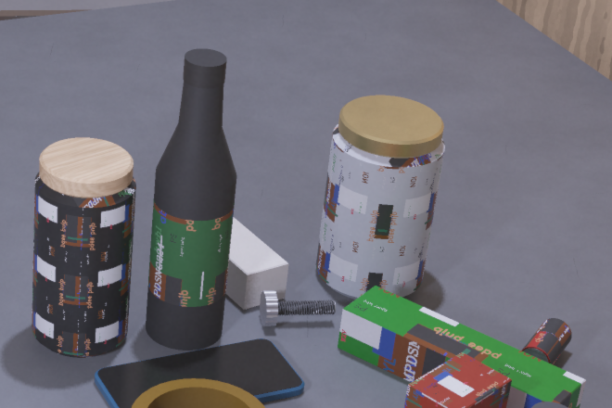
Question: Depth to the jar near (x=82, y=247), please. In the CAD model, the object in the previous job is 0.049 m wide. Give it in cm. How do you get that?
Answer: Actual size ≈ 7.1 cm
Edges: (33, 246), (131, 248)
Size in pixels = sqrt((131 - 33)^2 + (248 - 246)^2) = 98 px
Focal length ≈ 1740 px
Distance from the camera = focal length * actual size / size in pixels = 1740 * 7.1 / 98 = 126.1 cm
